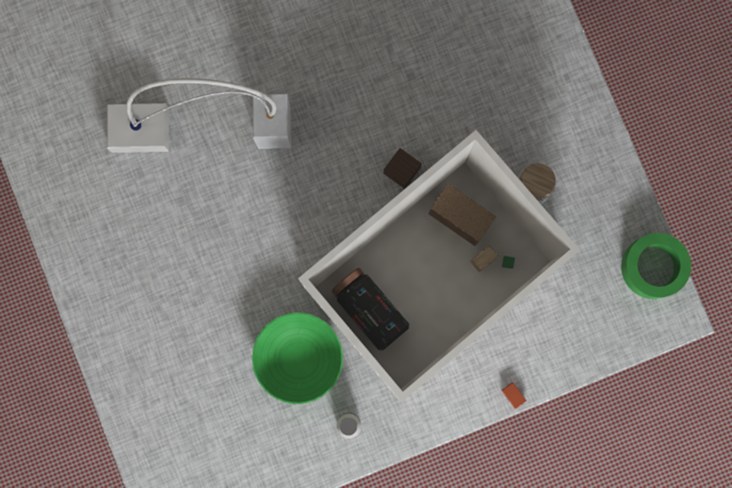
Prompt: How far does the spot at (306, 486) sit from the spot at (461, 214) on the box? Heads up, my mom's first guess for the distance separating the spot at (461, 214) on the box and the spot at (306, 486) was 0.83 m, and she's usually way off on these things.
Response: 0.55 m.

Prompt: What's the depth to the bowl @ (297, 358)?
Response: 2.2 m.

